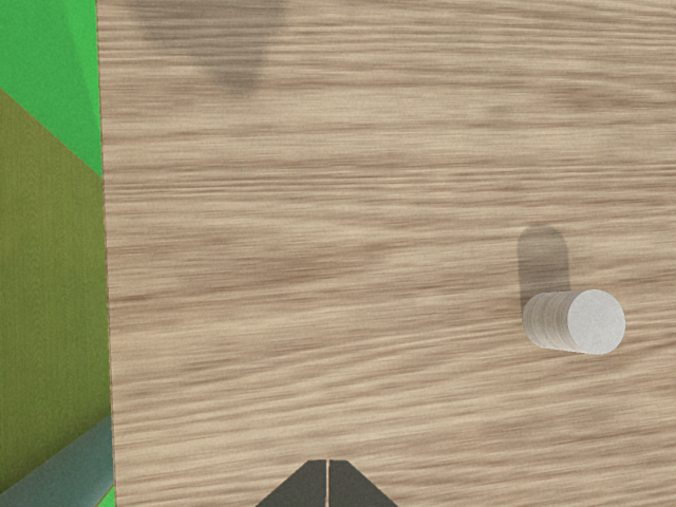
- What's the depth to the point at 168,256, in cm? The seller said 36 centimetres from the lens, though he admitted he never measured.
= 33.3
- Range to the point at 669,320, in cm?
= 39.5
